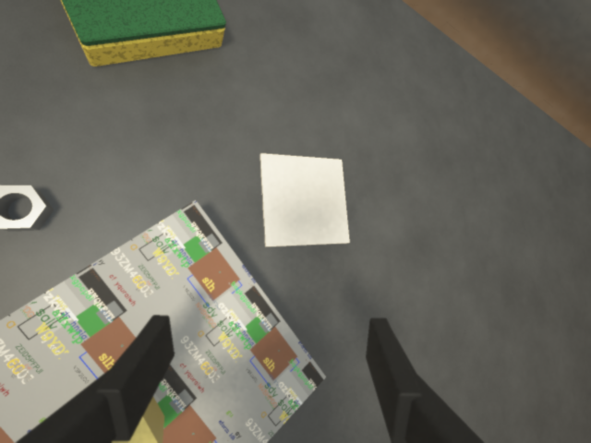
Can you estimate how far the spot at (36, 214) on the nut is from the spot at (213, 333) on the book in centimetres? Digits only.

12.9

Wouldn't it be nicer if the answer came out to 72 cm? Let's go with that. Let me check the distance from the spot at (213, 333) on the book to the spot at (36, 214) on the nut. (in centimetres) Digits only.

12.9

